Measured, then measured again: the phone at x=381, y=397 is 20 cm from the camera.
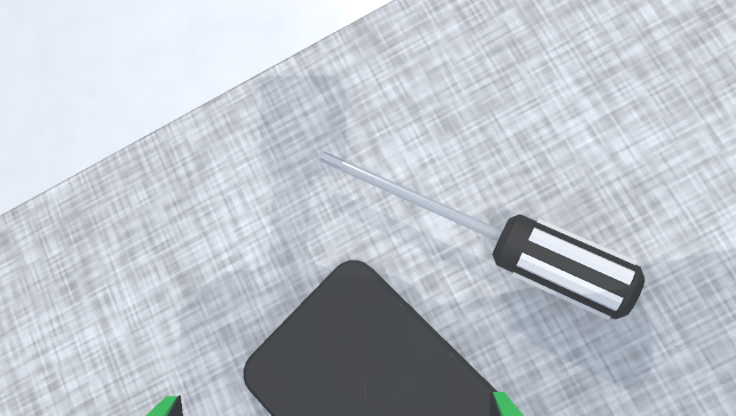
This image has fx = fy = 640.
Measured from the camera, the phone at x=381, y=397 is 20 cm away.
